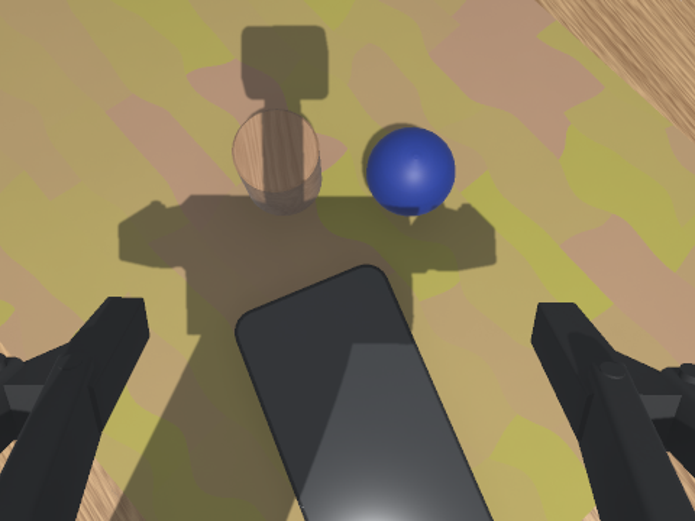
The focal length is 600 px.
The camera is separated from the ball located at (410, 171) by 26 cm.
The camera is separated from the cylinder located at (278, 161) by 26 cm.
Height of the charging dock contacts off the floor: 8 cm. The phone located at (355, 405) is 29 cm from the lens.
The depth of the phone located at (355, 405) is 29 cm.
